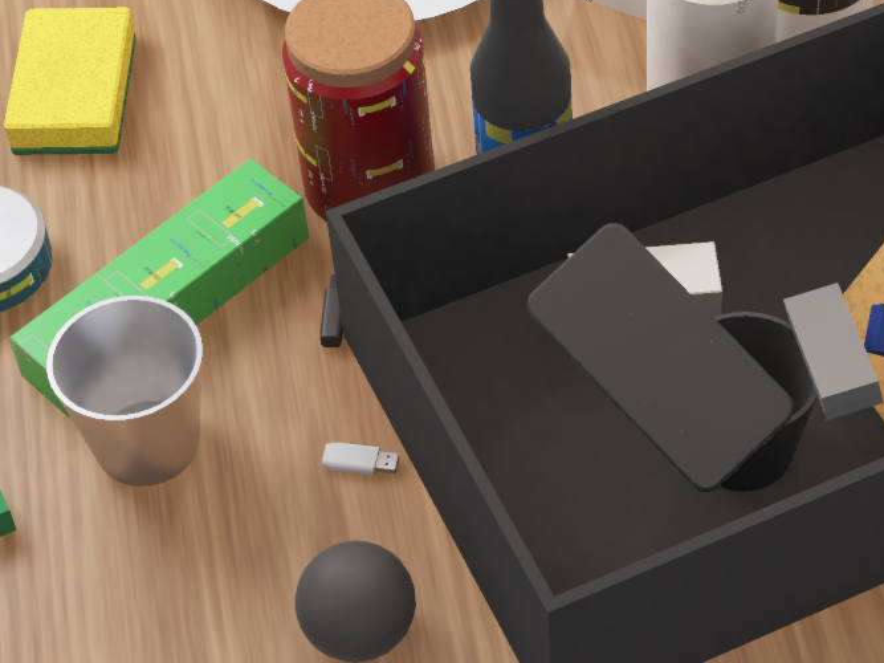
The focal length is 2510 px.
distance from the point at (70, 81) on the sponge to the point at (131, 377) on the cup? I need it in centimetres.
25 centimeters

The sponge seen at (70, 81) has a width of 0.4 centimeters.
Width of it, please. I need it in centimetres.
About 7 centimeters, going by the photo. Is 0.4 centimeters a typo?

